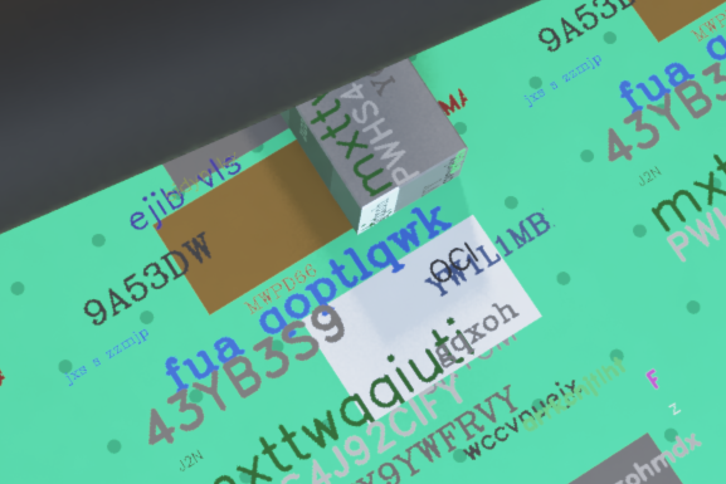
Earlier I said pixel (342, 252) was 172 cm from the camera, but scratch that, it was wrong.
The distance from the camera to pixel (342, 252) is 76 cm.
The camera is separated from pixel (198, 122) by 30 cm.
